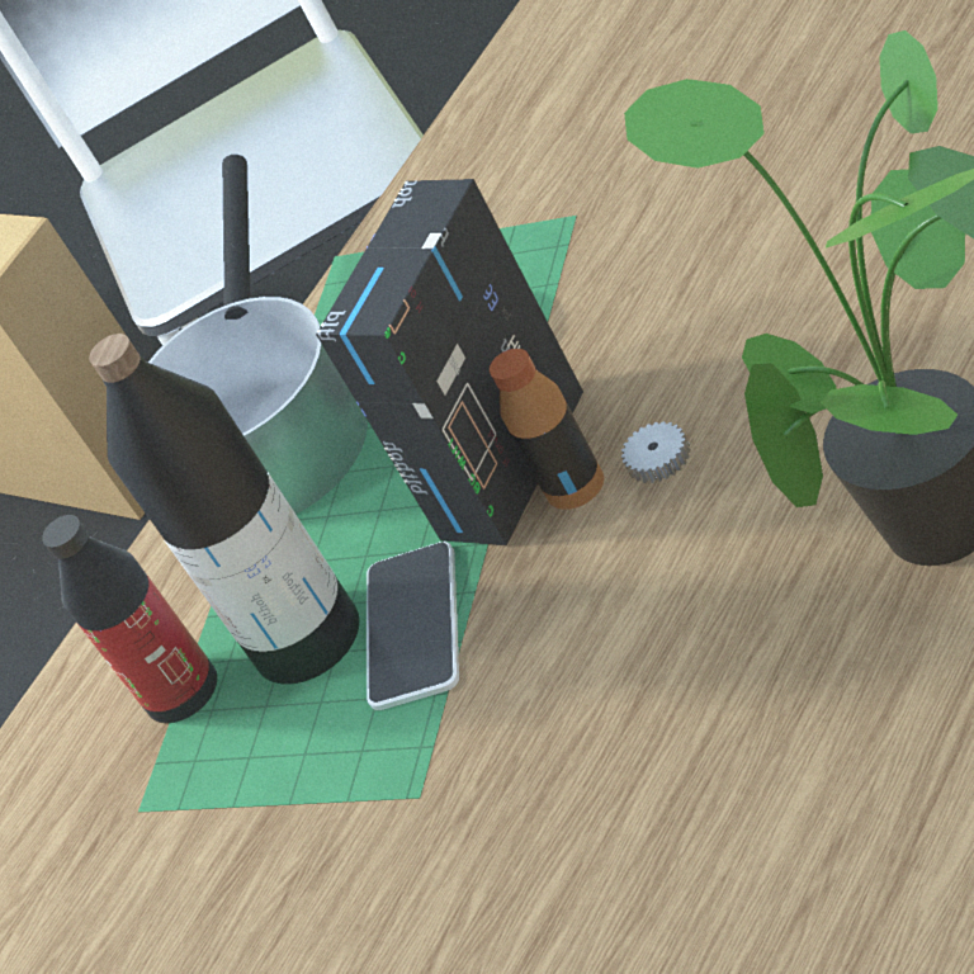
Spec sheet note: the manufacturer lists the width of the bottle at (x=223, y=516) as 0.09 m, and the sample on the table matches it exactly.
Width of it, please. 0.09 m.
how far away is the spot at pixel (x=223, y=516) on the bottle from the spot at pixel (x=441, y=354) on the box 0.2 m.
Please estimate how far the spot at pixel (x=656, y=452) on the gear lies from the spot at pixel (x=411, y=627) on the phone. 0.23 m.
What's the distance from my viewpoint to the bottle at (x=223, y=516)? 1.75 m.
